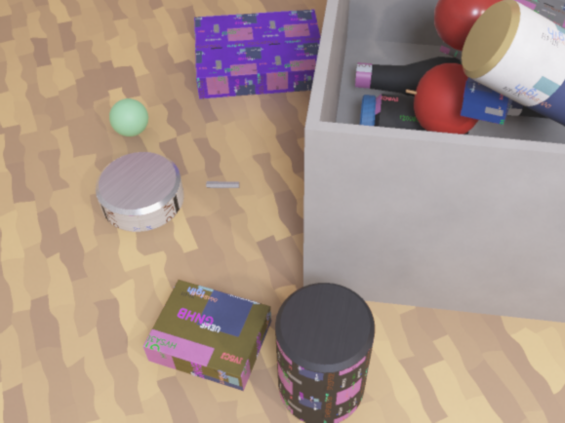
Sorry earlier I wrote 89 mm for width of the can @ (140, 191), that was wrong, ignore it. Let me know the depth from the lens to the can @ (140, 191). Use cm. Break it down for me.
Physical span ≈ 8.1 cm
Opposite edges: (99, 202), (180, 181)
Span in the image = √((180 - 99)² + (202 - 181)²) = 84 px
Focal length ≈ 670 px
Distance from the camera = focal length · physical span / span in the image = 670 · 8.1 / 84 = 64.6 cm
